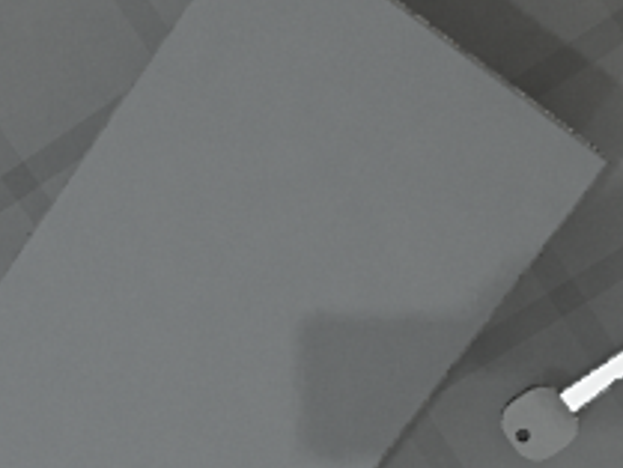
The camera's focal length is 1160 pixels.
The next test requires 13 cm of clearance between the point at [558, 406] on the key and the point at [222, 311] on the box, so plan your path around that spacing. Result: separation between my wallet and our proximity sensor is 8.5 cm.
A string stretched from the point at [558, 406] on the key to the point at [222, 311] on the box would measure 10.9 cm.
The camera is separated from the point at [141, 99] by 24.5 cm.
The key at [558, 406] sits 31 cm from the camera.
